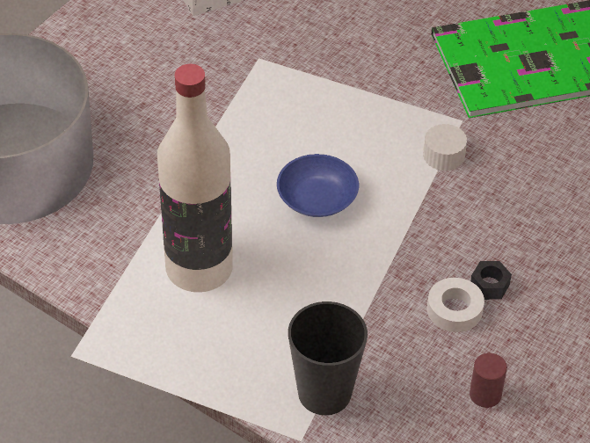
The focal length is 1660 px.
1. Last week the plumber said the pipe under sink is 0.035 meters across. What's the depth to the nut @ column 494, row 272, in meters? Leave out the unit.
1.9
